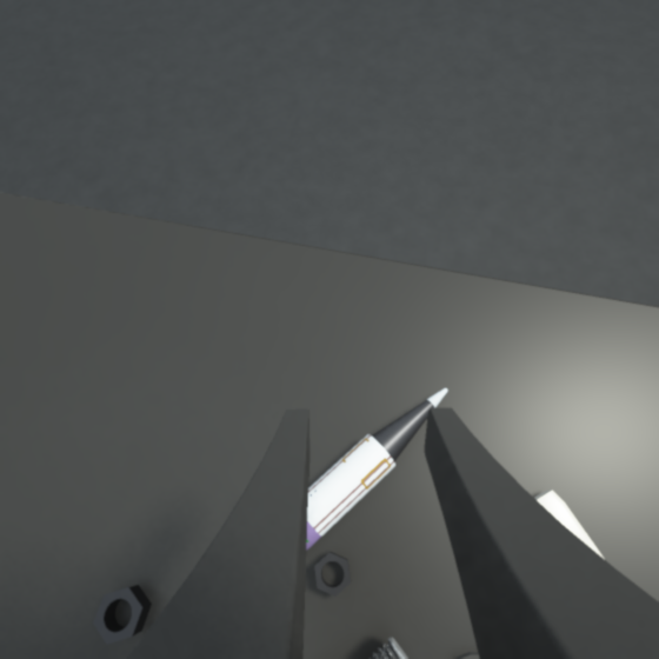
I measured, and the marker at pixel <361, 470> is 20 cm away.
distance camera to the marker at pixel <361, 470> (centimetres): 20
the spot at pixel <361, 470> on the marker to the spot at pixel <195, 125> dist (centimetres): 185
